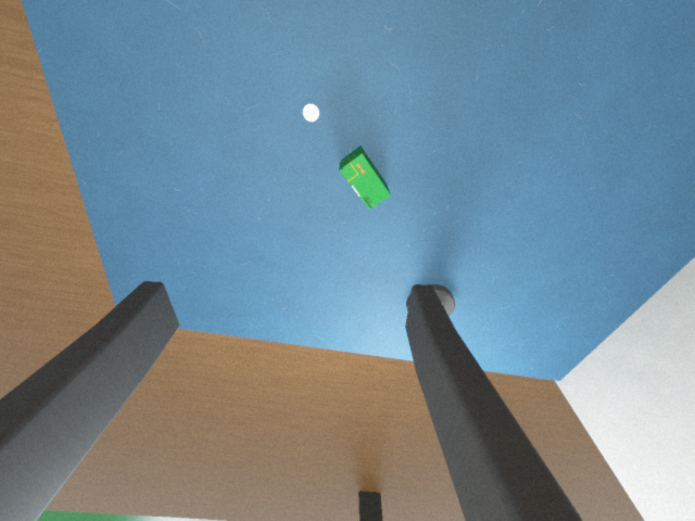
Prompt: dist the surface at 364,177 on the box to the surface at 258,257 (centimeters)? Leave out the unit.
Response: 24

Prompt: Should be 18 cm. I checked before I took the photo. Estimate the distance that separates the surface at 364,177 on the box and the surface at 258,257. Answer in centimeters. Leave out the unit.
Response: 18

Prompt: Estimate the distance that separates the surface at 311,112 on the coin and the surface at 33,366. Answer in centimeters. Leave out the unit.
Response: 178

